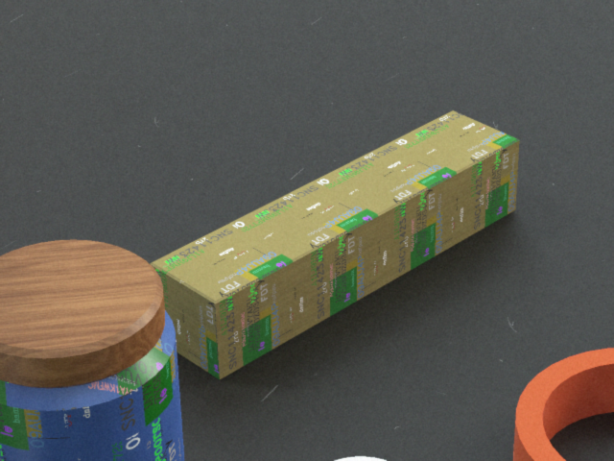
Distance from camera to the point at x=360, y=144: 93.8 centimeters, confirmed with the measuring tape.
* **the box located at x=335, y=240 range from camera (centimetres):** 77.7
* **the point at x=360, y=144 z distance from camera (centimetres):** 93.8
